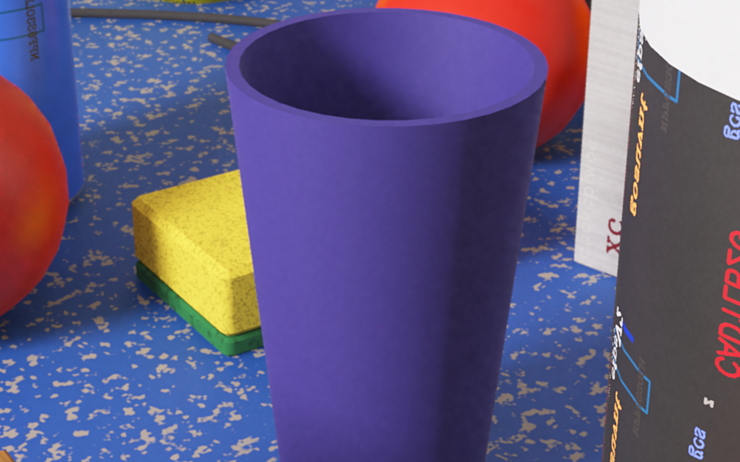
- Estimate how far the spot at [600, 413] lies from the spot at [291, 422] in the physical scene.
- 0.096 m
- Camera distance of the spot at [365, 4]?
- 0.732 m
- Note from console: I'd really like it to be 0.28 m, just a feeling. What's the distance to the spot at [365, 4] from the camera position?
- 0.732 m
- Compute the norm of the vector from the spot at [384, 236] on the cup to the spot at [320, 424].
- 0.056 m
